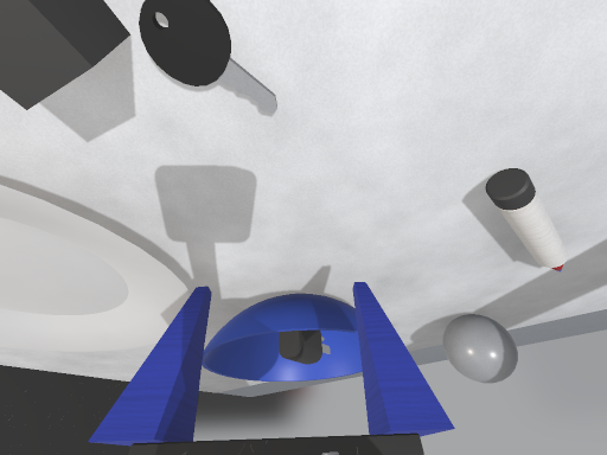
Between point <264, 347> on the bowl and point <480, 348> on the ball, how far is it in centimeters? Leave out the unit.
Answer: 18.5
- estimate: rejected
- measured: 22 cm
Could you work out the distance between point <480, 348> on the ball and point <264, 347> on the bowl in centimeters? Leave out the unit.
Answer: 22
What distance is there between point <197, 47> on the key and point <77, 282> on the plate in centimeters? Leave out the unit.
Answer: 20.3
